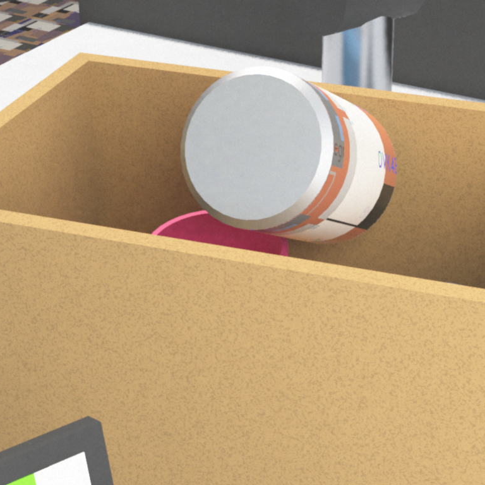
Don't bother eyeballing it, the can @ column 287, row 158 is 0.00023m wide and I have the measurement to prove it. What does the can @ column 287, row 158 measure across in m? It looks closer to 0.072m, so I'd double-check that 0.00023m.
